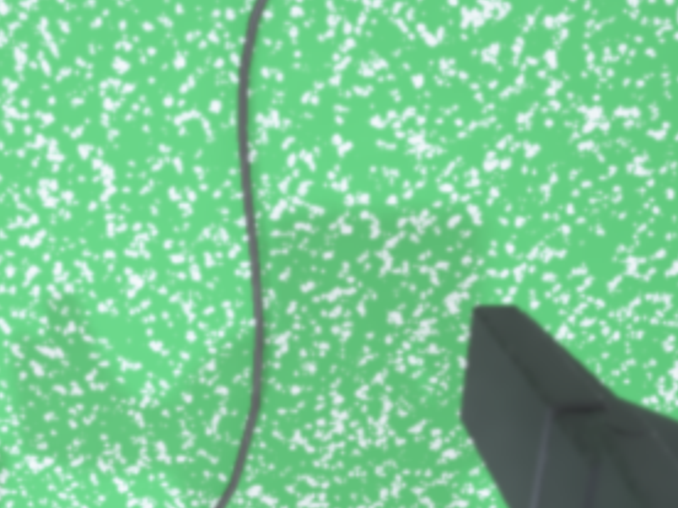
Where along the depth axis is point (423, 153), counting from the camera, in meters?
0.21
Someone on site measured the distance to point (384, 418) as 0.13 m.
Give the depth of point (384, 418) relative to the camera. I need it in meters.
0.13
